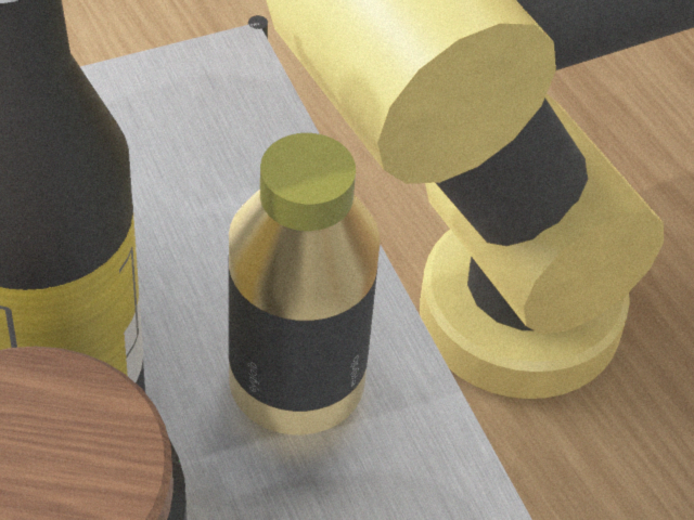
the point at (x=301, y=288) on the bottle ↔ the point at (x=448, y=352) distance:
442 mm
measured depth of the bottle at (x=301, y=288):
547 mm
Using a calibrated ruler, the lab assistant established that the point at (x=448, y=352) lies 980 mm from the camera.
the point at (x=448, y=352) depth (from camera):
980 mm
